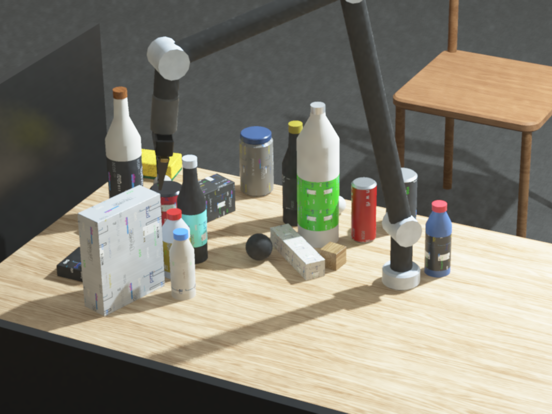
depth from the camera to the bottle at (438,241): 3.4 m
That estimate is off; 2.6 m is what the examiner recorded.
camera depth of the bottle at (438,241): 2.6 m
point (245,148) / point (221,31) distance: 0.57 m
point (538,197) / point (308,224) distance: 1.4 m
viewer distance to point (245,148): 2.85 m
